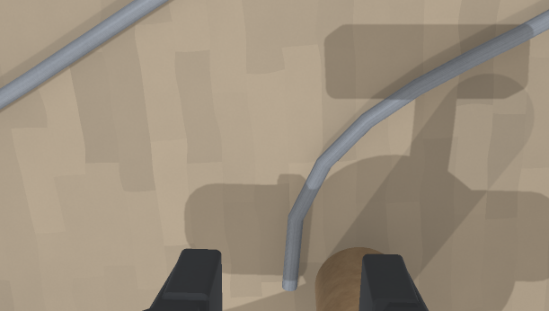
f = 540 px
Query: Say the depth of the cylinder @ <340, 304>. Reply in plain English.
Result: The camera sees the cylinder @ <340, 304> at a depth of 0.199 m.
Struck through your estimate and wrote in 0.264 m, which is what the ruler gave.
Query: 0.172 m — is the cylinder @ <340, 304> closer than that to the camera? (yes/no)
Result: no
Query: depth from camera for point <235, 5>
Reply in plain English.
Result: The distance between the lens and point <235, 5> is 0.272 m.
